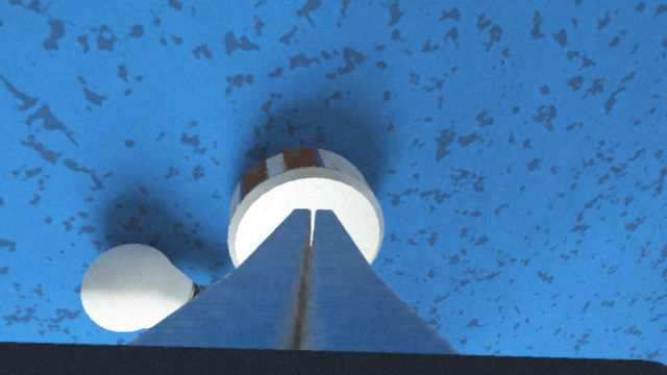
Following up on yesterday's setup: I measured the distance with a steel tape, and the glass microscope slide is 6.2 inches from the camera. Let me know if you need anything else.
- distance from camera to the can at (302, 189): 7.8 inches
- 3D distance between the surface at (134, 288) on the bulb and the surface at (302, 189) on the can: 3.8 inches
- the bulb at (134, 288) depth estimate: 7.8 inches
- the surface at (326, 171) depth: 7.8 inches
